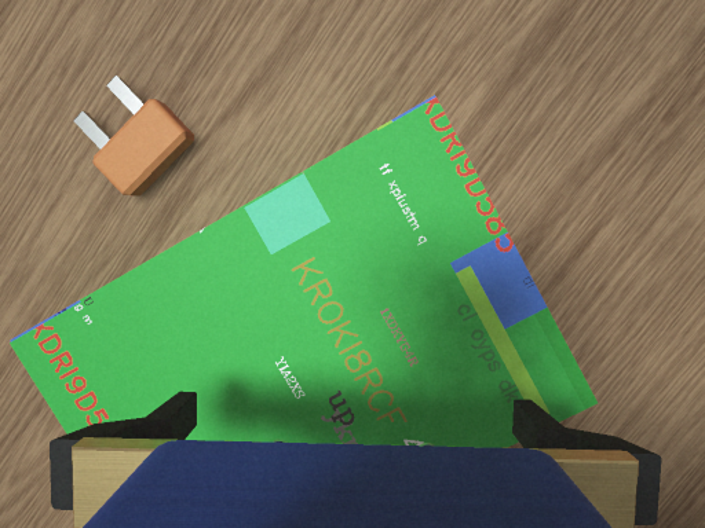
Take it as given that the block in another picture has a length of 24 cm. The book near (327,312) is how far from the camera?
It's 18.7 cm away.
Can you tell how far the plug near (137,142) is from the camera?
20.6 cm, roughly.
